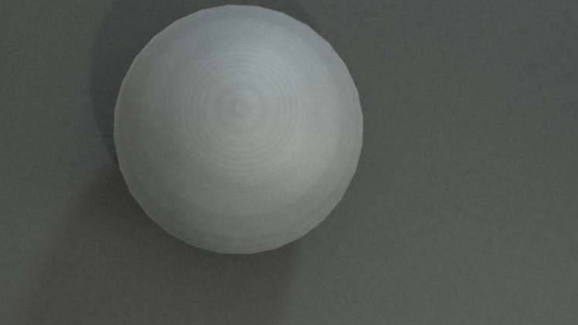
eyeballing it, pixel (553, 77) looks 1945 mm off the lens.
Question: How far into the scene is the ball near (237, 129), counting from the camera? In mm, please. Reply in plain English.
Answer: The scene depth at the ball near (237, 129) is 356 mm.

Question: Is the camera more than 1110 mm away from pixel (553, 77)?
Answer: No.

